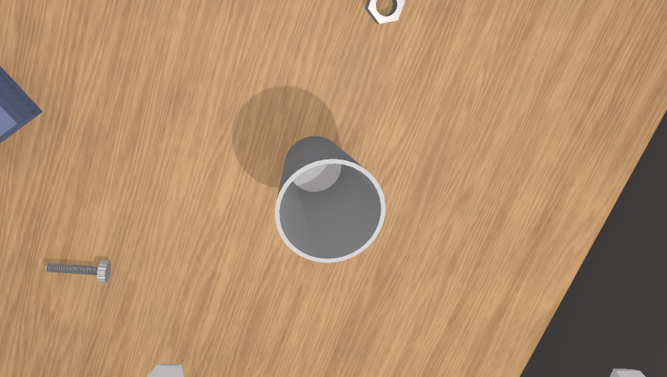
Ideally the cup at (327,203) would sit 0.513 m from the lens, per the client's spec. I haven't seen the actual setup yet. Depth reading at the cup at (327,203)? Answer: 0.425 m
